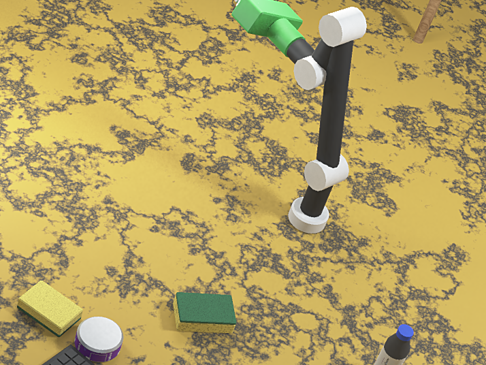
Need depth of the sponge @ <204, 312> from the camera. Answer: Roughly 238 cm.
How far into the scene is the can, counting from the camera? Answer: It's about 226 cm away.
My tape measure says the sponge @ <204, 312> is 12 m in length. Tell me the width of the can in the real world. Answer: Somewhere near 8 cm.
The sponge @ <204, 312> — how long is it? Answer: 12 m can't be right. It looks like about 12 cm.
